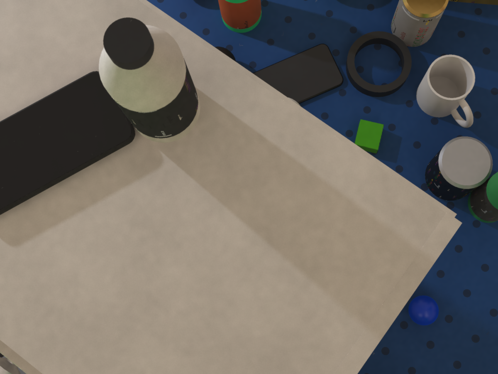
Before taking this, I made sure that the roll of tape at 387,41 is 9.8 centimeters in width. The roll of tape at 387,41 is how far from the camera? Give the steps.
Real size = 9.8 cm (from the question)
Opposite edges: (347, 56), (409, 72)
Size in the image = sqrt((409 - 347)^2 + (72 - 56)^2) = 64 px
Focal length ≈ 750 px
Depth = focal length * real size / size in the image = 750 * 9.8 / 64 = 114.8 cm
